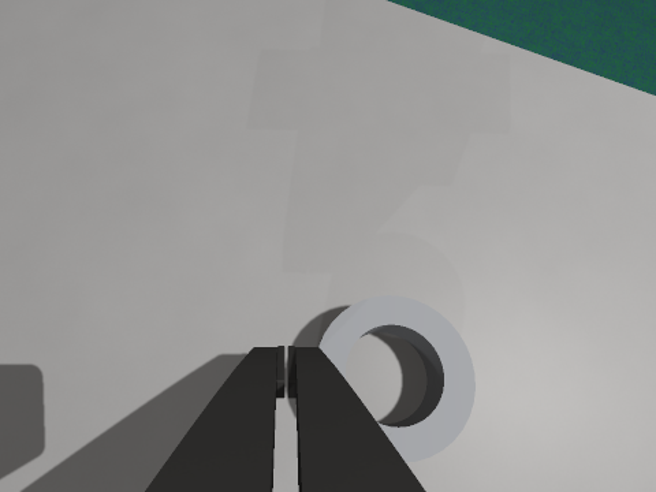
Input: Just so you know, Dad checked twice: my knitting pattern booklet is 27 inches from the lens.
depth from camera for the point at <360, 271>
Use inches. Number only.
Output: 6.8
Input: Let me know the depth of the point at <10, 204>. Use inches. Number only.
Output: 6.7
